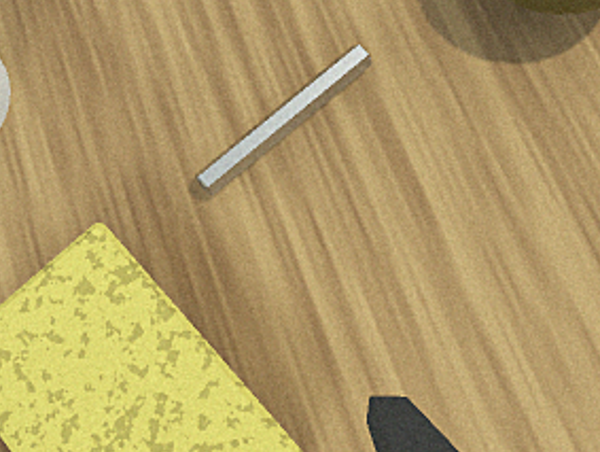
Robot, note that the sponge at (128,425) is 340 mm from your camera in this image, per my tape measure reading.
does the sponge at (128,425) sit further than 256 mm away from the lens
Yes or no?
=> Yes
